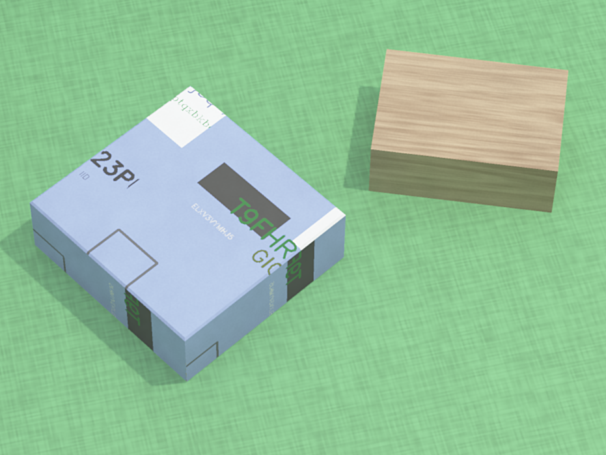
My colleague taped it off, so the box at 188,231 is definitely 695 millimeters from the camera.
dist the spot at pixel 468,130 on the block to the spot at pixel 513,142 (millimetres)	13
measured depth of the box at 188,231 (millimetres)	695
